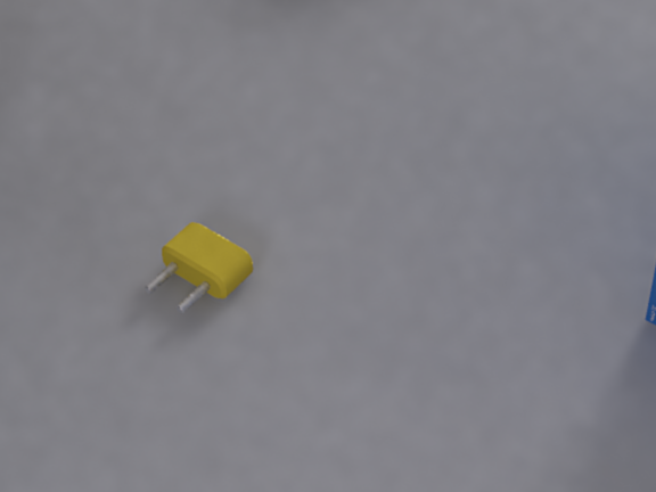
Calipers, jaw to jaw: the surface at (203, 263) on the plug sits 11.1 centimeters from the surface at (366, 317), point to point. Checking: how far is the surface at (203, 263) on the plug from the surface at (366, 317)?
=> 11.1 centimeters
